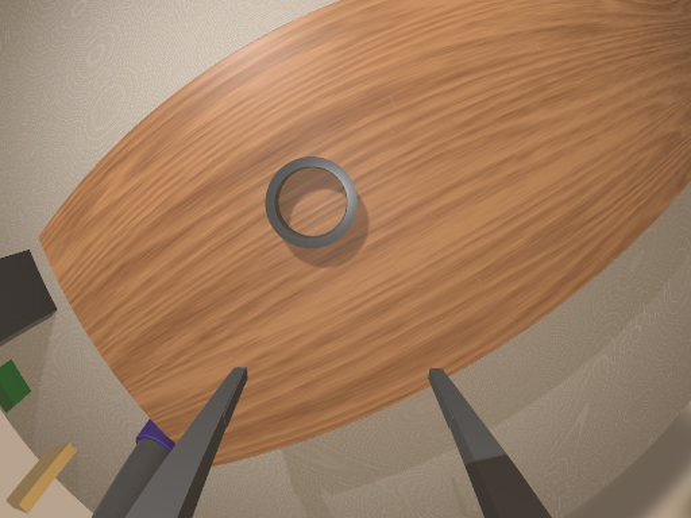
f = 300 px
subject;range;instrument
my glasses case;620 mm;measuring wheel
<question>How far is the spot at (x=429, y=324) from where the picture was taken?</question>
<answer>368 mm.</answer>
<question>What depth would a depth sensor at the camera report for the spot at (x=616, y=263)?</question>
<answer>1304 mm.</answer>
